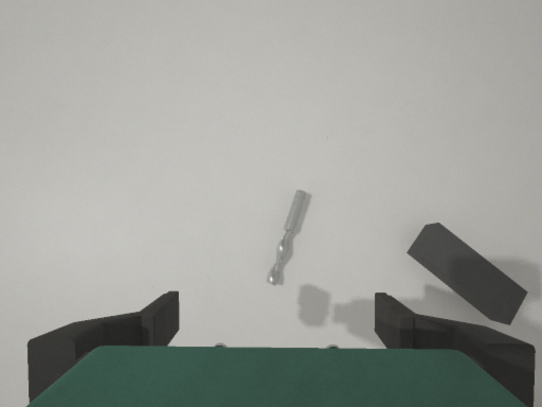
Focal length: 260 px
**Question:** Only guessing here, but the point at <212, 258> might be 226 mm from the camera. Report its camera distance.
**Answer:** 245 mm.

